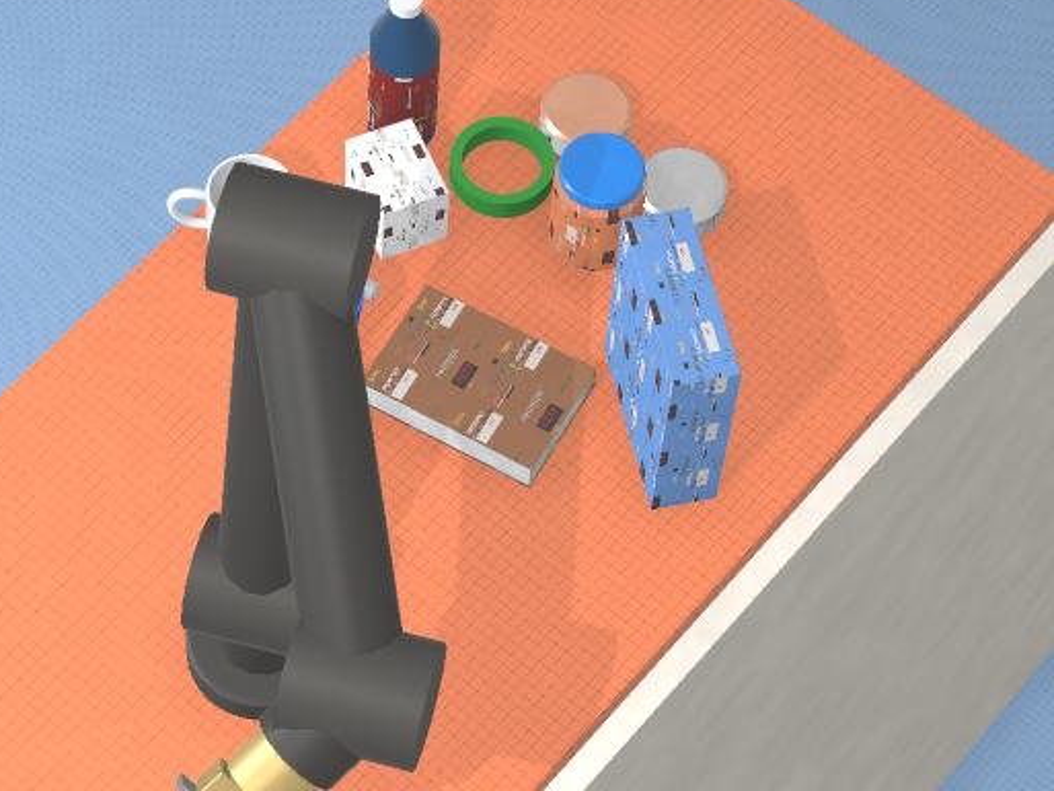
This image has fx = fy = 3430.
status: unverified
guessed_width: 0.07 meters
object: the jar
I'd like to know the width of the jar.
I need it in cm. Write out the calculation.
Distance from the camera ≈ 307.2 cm
Opposite edges: (553, 196), (643, 206)
Size in the image = √((643 - 553)² + (206 - 196)²) = 91 px
True size = distance from the camera · size in the image / focal length = 307.2 · 91 / 3430 = 8.2 cm
